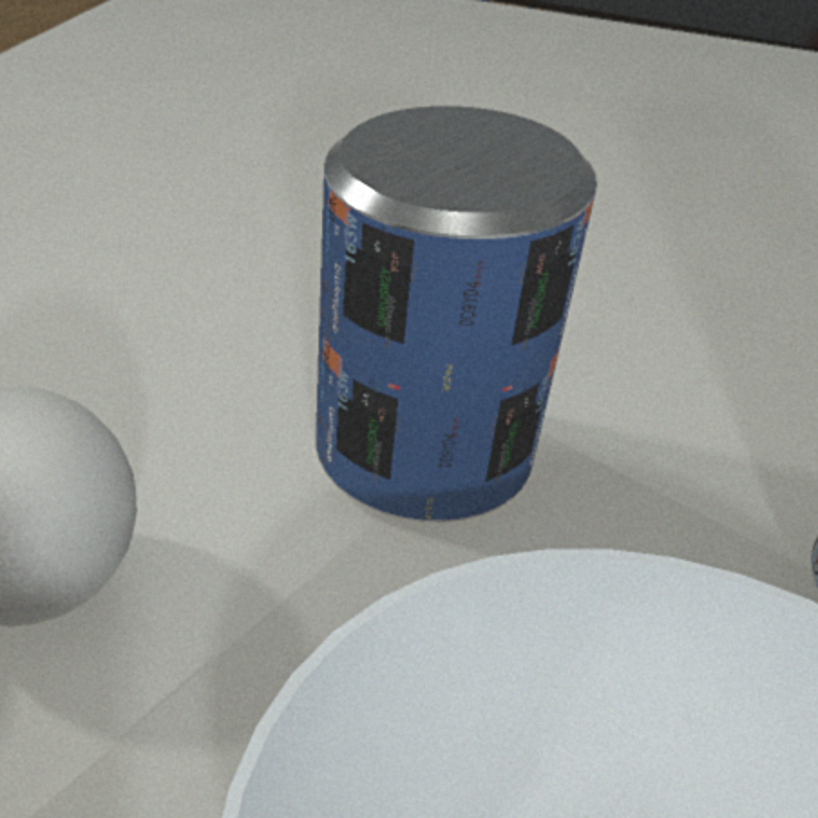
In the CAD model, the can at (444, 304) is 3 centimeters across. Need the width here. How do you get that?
True size = 3.0 cm (your figure)
Answer: 3.0 cm
